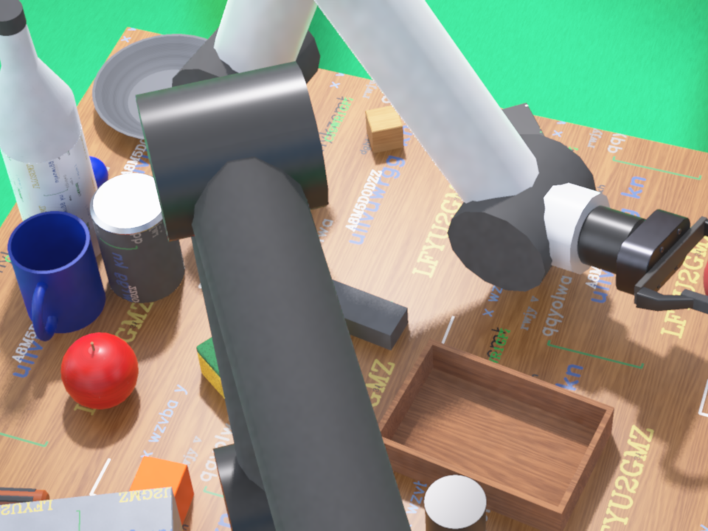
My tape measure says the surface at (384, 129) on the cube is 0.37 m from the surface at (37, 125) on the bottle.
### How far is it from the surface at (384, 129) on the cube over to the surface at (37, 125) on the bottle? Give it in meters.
0.37

